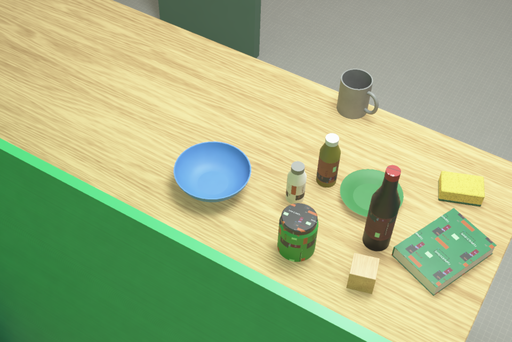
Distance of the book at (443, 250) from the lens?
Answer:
Approximately 1.52m.
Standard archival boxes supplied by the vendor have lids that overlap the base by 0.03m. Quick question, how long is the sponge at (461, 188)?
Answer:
Approximately 0.1m.
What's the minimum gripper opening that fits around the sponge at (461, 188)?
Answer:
Approximately 0.07m.
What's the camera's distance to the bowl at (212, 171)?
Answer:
Approximately 1.69m.
